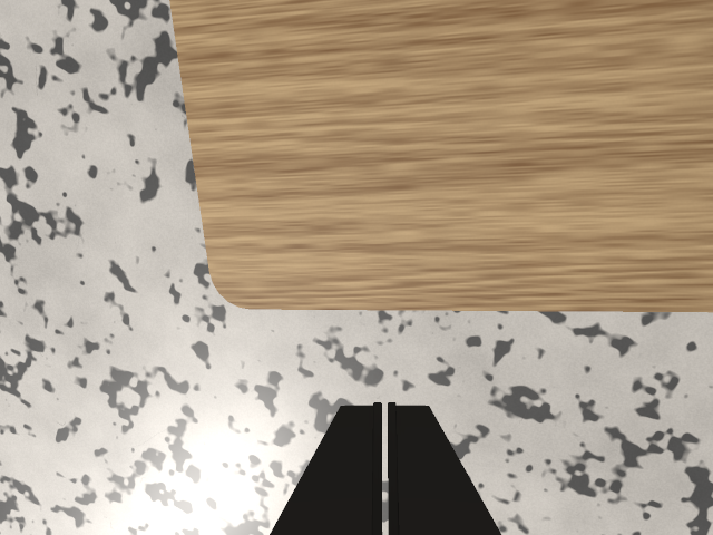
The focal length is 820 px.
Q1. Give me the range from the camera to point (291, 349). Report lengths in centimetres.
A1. about 33.3cm

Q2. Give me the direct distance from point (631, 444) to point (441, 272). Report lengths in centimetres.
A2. about 9.5cm

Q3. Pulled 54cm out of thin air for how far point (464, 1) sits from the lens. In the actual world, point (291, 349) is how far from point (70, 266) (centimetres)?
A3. about 10.4cm

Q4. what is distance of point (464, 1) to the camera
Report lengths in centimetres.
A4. about 27.6cm

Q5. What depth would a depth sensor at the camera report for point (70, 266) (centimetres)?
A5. about 35.3cm

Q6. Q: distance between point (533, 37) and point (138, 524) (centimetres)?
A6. about 27.8cm

